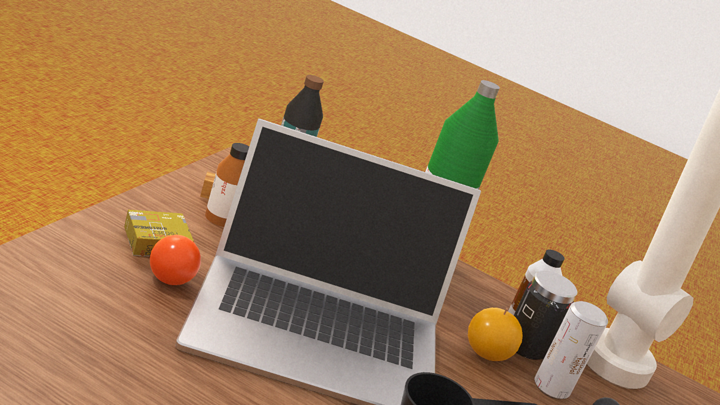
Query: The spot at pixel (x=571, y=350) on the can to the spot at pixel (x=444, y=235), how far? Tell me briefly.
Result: Around 233 mm.
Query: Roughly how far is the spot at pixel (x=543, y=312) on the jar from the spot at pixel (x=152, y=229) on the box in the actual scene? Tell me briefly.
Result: Around 556 mm.
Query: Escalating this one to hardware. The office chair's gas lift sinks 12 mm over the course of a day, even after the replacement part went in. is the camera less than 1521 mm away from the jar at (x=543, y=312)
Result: yep
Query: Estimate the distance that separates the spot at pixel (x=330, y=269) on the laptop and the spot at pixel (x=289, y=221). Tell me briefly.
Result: Roughly 88 mm.
